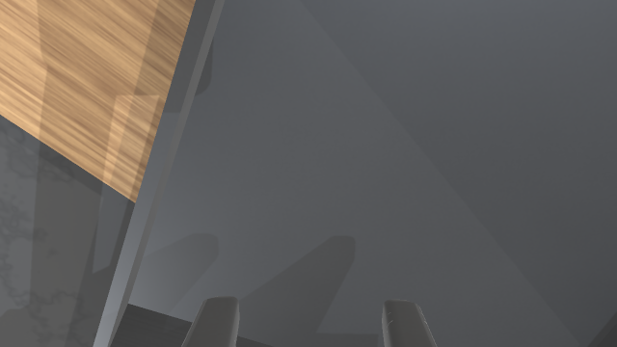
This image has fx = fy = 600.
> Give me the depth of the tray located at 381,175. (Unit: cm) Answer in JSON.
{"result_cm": 14}
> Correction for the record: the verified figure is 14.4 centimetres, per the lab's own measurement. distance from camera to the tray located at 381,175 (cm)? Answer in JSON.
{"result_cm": 14.4}
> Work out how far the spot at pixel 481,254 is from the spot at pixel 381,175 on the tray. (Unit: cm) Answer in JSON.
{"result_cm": 3.6}
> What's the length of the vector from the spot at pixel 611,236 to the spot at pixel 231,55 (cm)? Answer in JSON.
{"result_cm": 10.5}
